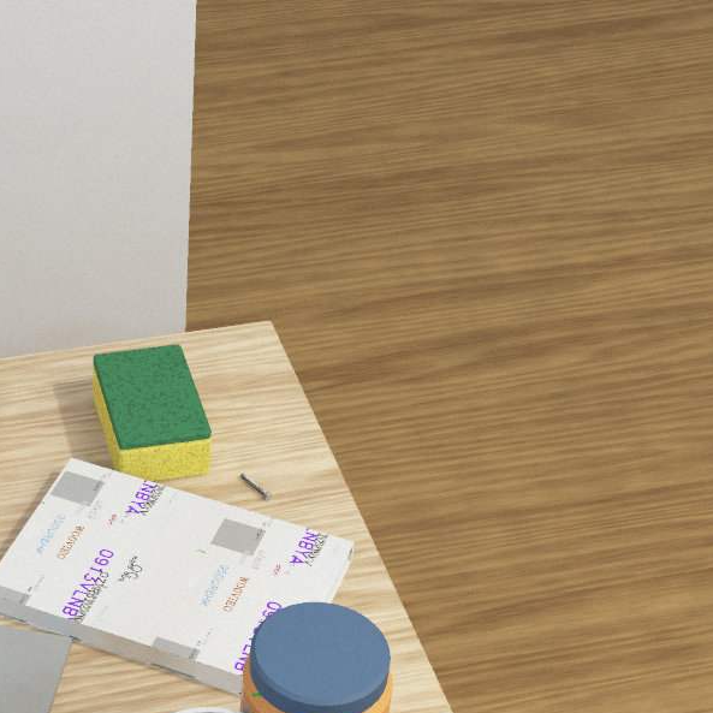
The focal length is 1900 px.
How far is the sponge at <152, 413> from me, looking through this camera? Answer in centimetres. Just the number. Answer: 112.8
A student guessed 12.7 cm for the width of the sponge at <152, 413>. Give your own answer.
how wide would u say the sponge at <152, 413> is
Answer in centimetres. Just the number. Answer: 6.1
